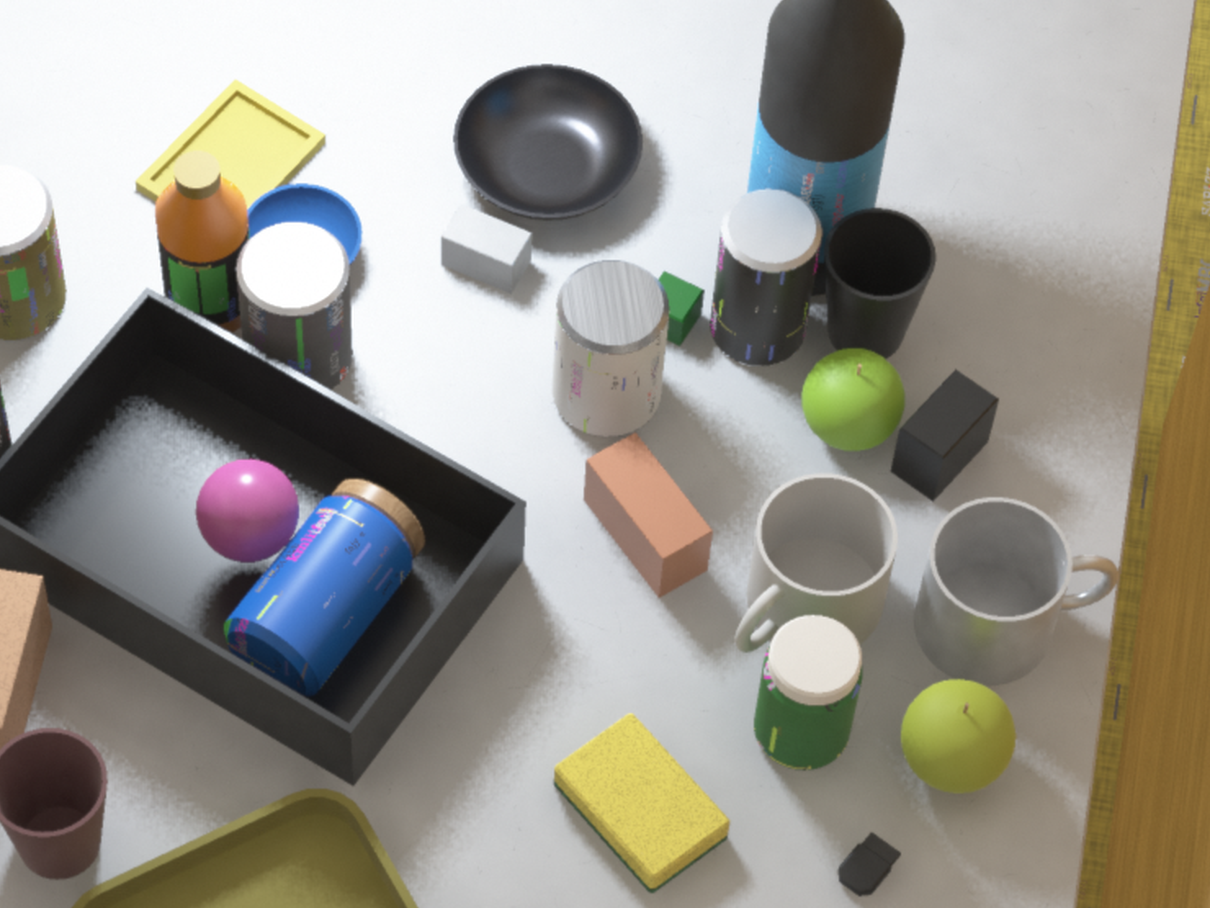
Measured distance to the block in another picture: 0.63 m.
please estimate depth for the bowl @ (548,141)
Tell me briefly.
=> The bowl @ (548,141) sits 2.52 m from the camera.
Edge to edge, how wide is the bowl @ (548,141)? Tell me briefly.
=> Edge to edge, the bowl @ (548,141) spans 0.13 m.
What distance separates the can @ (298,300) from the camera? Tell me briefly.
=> The camera depth at the can @ (298,300) is 2.32 m.
